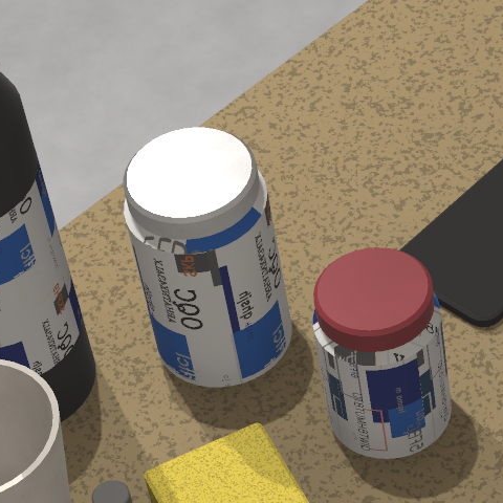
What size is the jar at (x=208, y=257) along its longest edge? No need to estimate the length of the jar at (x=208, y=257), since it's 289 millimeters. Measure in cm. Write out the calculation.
Actual span = 28.9 cm (your figure)
So the length is 28.9 cm.
